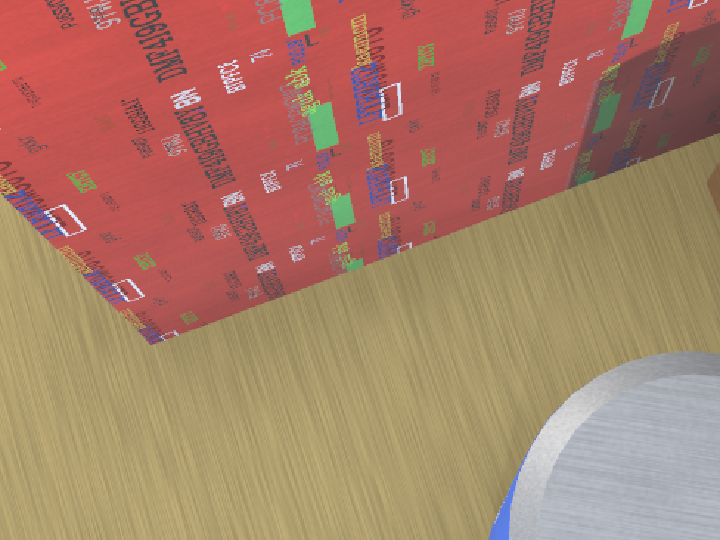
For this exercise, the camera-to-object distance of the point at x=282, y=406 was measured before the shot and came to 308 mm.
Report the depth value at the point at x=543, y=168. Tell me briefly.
The depth is 291 mm.

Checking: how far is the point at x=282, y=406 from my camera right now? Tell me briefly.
308 mm.

